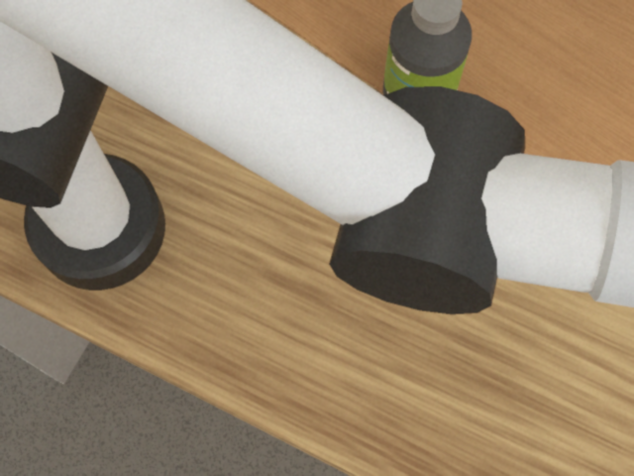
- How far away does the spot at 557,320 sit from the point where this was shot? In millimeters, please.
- The distance between the lens and the spot at 557,320 is 579mm.
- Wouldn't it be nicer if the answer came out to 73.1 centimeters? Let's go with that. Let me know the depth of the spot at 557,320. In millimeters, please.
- The spot at 557,320 sits 579mm from the camera.
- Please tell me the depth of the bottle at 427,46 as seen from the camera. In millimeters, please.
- The camera depth at the bottle at 427,46 is 548mm.
